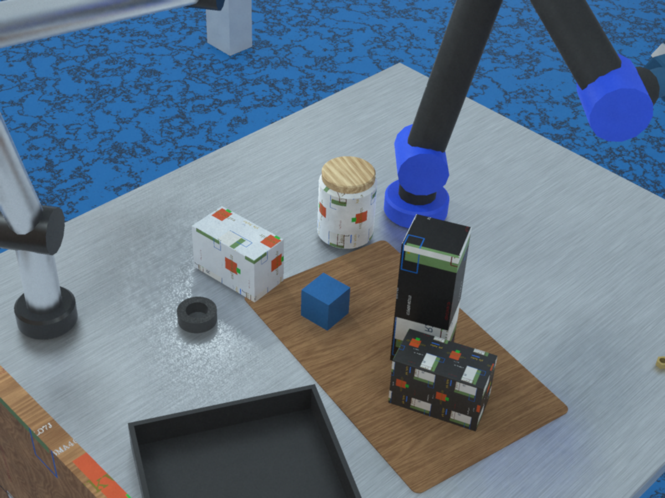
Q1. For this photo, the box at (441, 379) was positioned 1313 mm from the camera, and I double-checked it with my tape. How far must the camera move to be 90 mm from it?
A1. 1223 mm

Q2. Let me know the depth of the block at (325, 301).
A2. 1456 mm

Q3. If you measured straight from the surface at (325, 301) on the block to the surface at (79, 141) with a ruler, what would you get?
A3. 2167 mm

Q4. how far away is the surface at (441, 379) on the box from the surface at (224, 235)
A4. 400 mm

